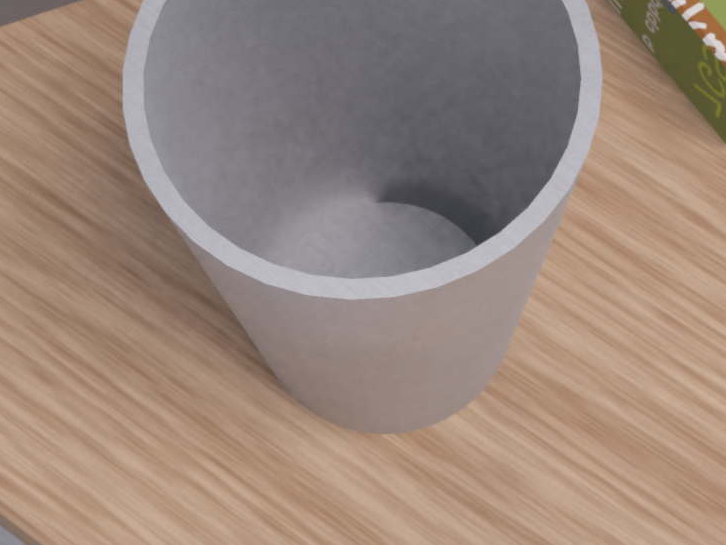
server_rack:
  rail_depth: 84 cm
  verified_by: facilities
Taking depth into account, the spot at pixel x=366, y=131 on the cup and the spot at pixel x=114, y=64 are 6.7 cm apart.
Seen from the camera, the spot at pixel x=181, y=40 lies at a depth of 28.8 cm.
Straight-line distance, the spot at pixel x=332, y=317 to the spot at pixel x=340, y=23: 6.3 cm.
